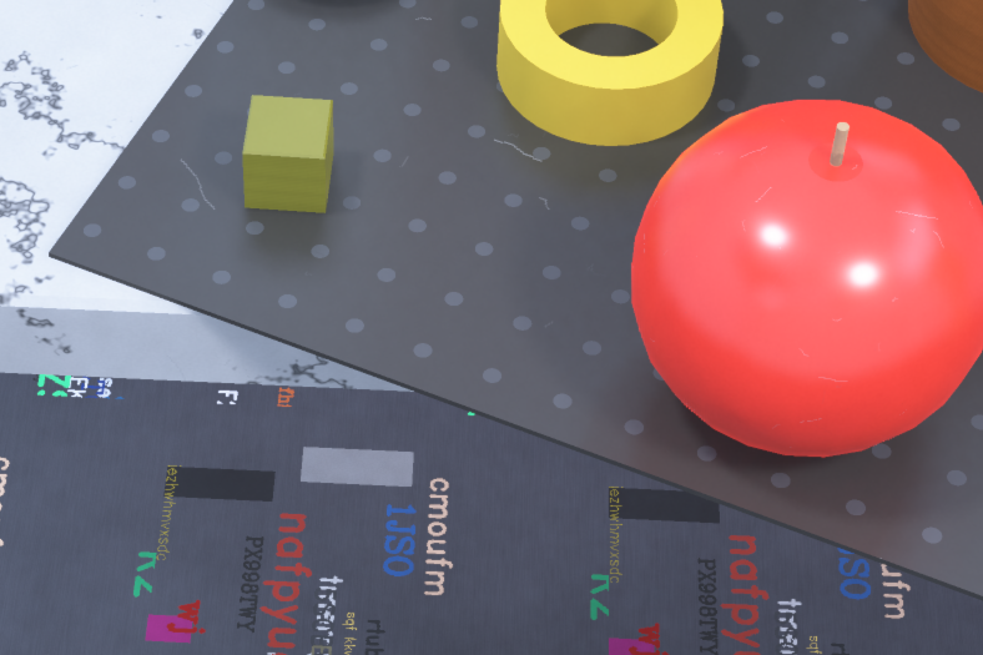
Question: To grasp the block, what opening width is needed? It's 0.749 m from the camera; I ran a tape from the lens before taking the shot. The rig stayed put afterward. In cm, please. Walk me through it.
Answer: Depth = 74.9 cm (from the question)
Opposite edges: (244, 150), (332, 156)
Size in the image = √((332 - 244)² + (156 - 150)²) = 88 px
Focal length ≈ 2690 px
Real size = depth × size in the image / focal length = 74.9 × 88 / 2690 = 2.5 cm
